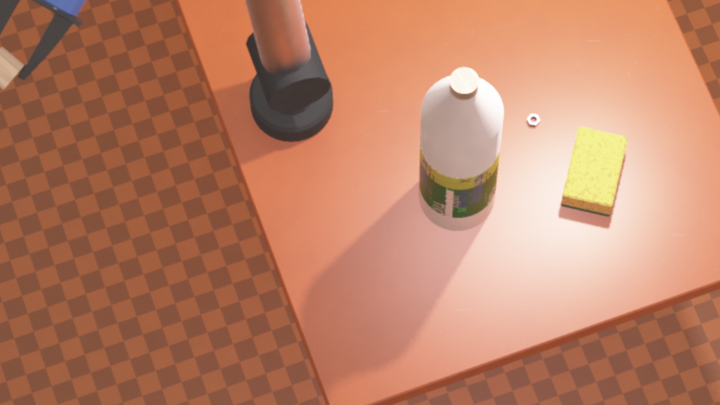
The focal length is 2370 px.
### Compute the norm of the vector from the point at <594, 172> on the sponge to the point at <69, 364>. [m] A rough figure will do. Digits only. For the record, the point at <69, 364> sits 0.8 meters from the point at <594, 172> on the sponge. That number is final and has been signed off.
0.8

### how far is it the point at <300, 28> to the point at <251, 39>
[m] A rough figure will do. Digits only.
0.1

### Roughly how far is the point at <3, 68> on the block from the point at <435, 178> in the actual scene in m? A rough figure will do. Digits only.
0.4

